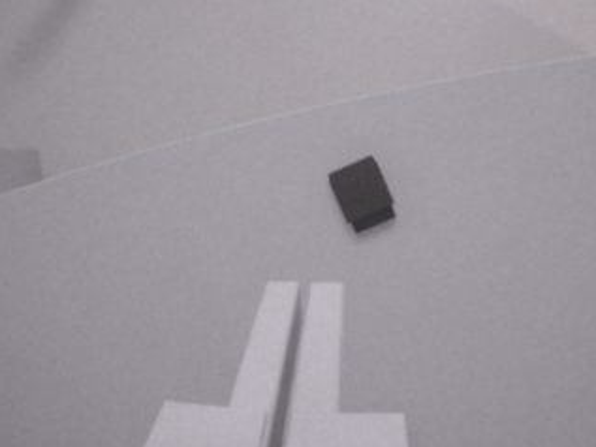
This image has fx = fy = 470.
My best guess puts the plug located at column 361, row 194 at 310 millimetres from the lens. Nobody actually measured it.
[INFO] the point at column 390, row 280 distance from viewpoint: 307 millimetres
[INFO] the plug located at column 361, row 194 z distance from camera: 295 millimetres
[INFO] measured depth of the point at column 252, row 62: 1141 millimetres
